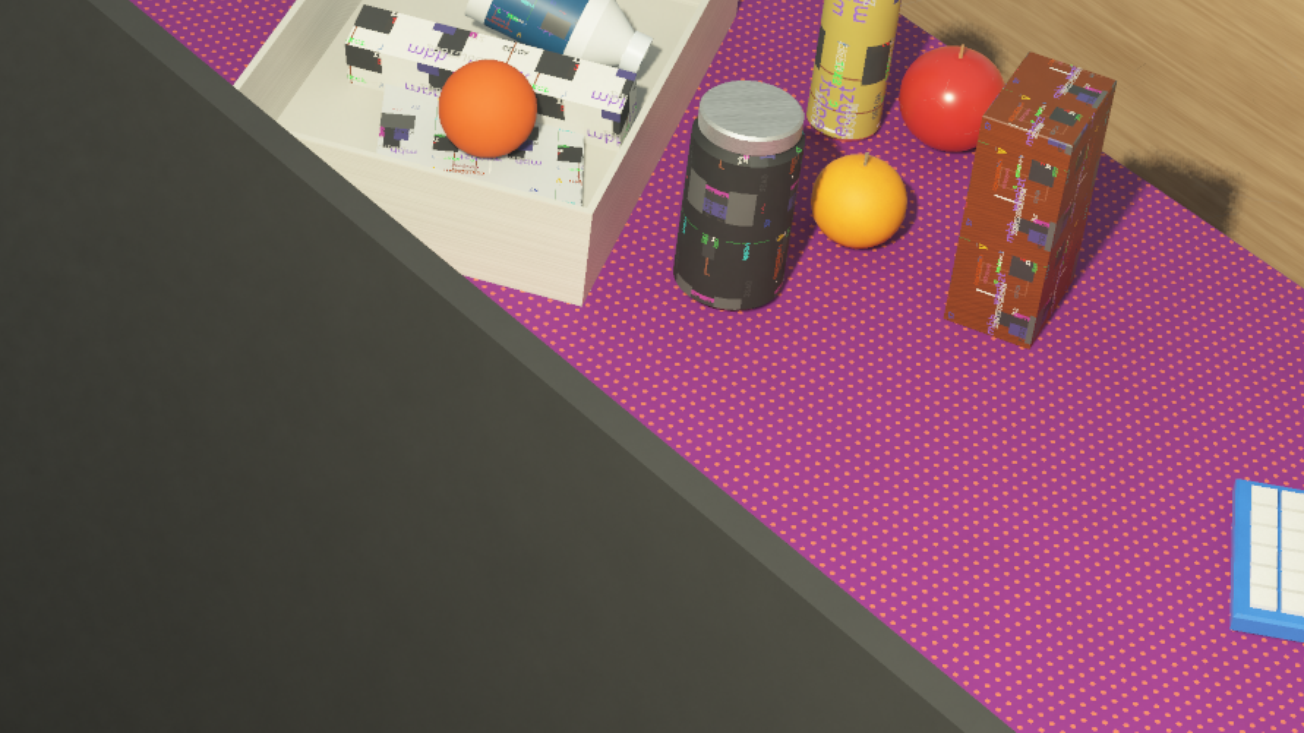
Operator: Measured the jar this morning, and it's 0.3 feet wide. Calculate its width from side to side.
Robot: 0.3 feet
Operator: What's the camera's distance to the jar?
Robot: Approximately 9.2 feet
